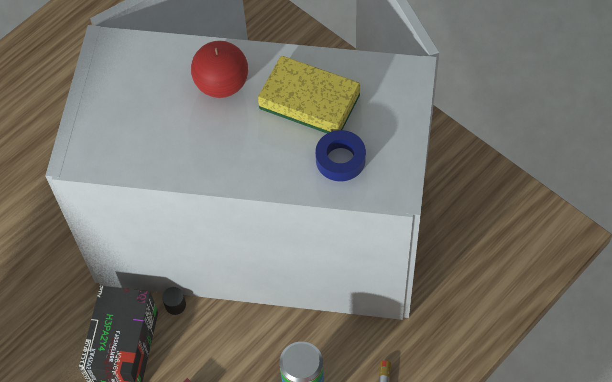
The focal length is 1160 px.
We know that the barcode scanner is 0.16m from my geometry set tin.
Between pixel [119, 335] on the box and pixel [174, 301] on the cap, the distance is 0.1m.
